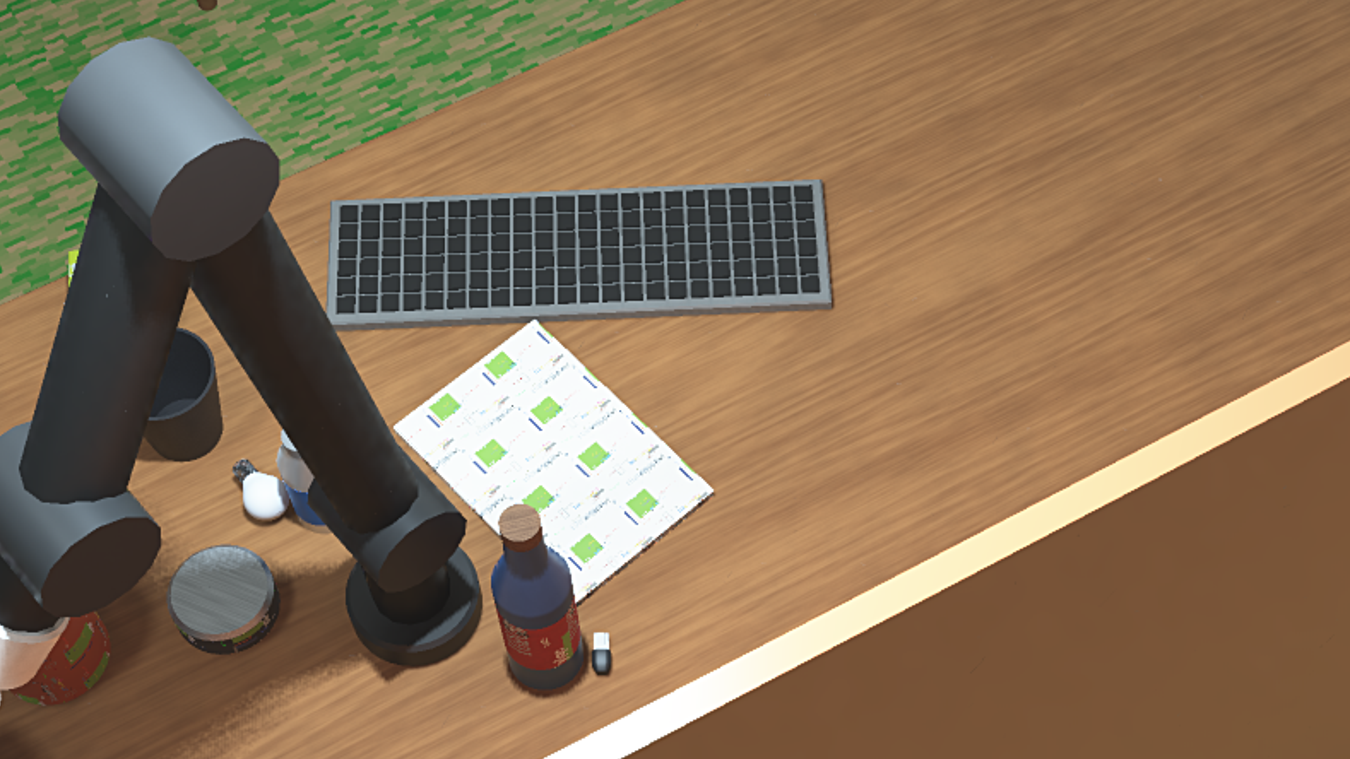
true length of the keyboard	1.4 ft
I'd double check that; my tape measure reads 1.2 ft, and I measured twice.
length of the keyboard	1.2 ft
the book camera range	5 ft
